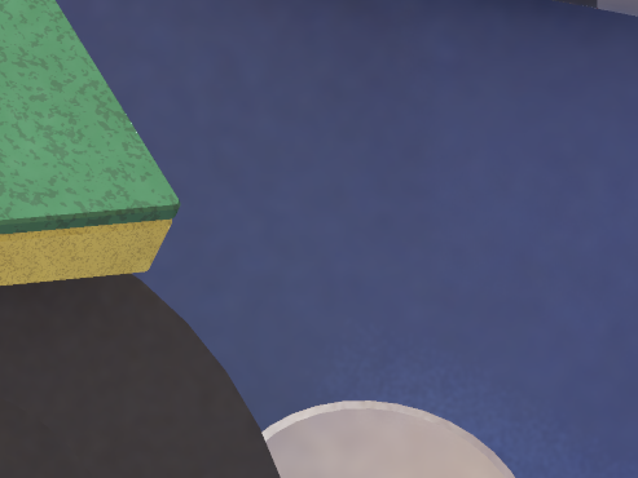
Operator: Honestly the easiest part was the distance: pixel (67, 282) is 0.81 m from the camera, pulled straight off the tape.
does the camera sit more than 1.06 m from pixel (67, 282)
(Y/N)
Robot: N
